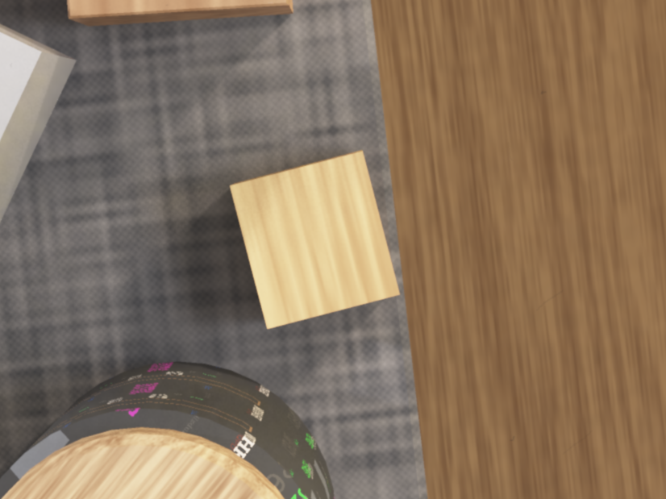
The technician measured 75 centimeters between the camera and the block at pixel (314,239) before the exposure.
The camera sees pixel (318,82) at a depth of 78 centimeters.
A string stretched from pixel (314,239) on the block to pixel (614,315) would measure 115 centimeters.
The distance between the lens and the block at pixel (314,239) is 75 centimeters.
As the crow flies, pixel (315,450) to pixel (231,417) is 9 centimeters.
